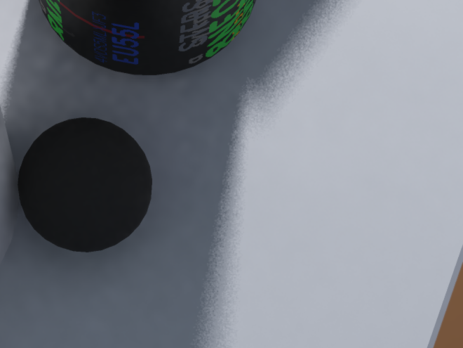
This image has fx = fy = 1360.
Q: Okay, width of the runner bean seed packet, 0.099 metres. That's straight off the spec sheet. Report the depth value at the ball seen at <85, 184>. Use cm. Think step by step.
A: Real span: about 3.9 cm
Opposite edges: (37, 137), (132, 232)
Span in the image = sqrt((132 - 37)^2 + (232 - 137)^2) = 134 px
Depth = focal length * real span / span in the image = 1360 * 3.9 / 134 = 39.6 cm
